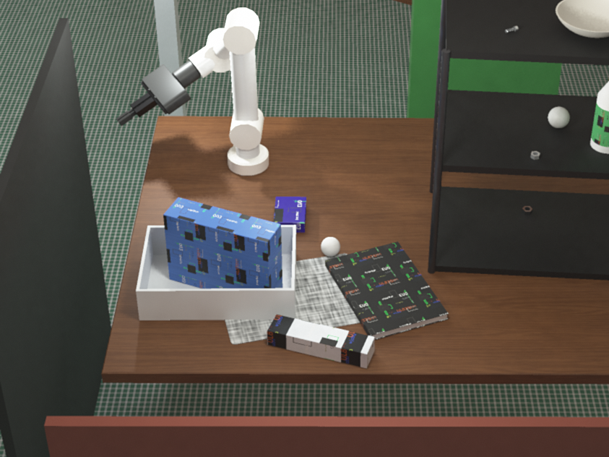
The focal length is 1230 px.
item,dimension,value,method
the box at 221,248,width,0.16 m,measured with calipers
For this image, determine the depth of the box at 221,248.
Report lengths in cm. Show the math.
True span = 16.0 cm (your figure)
Edges: (222, 209), (222, 288)
Span in pixels = 288 - 209 = 79 px
Distance from the camera = focal length * true span / span in pixels = 1230 * 16.0 / 79 = 249.1 cm
